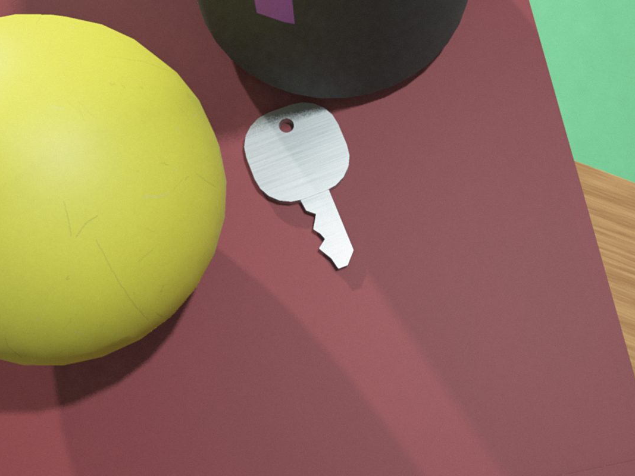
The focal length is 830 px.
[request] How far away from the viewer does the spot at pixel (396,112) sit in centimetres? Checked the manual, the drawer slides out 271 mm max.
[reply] 21.9
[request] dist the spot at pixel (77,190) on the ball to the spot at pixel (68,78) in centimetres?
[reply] 2.1
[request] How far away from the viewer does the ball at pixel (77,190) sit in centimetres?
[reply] 14.4
